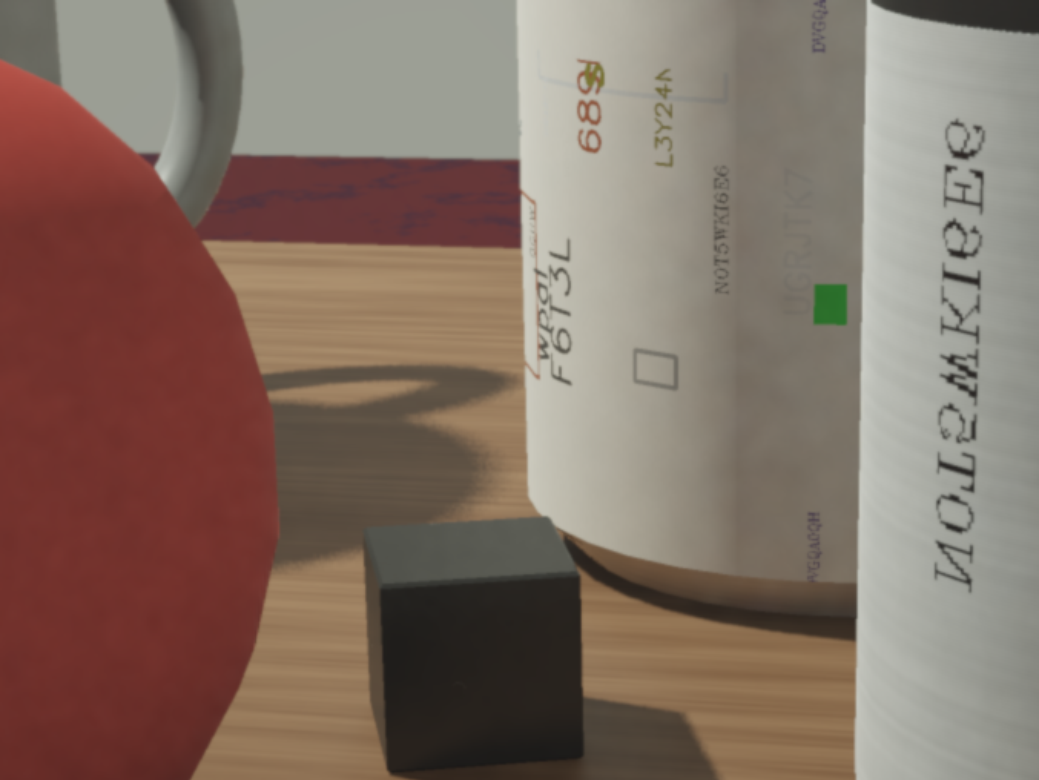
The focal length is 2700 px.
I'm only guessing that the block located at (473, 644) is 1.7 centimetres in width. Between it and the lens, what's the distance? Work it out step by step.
True span ≈ 2.0 cm
Edges: (368, 650), (581, 637)
Span in pixels = √((581 − 368)² + (650 − 637)²) = 213 px
Depth = focal length × true span / span in pixels = 2700 × 2.0 / 213 = 25.4 cm
